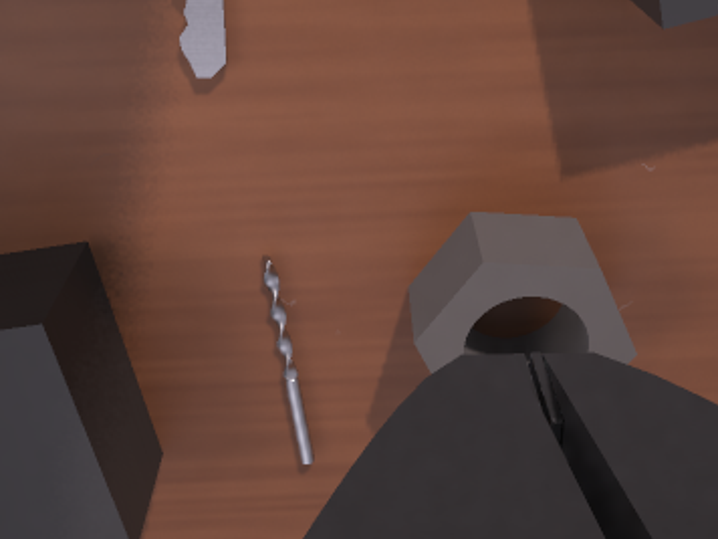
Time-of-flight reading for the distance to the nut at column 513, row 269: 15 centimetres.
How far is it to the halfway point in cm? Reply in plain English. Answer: That would be 7.5 centimetres.
